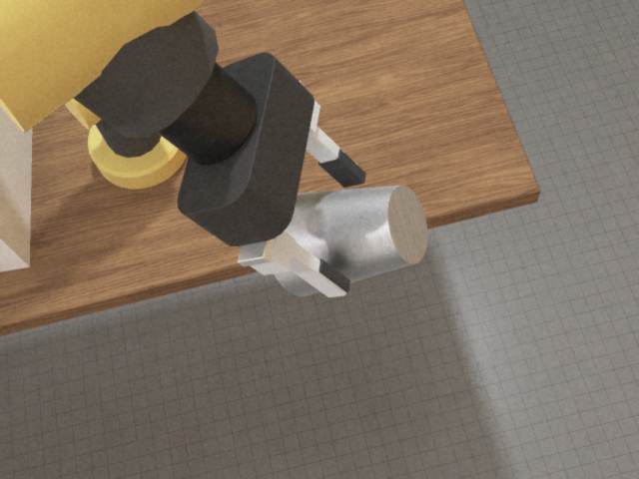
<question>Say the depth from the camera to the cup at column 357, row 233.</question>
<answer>~18.6in</answer>
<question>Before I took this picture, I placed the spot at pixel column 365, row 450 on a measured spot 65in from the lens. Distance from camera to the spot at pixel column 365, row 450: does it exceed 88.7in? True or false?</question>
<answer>false</answer>
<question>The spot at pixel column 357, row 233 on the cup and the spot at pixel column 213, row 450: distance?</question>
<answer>~51.5in</answer>
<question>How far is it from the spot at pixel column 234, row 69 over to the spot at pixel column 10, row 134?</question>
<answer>~23.1in</answer>
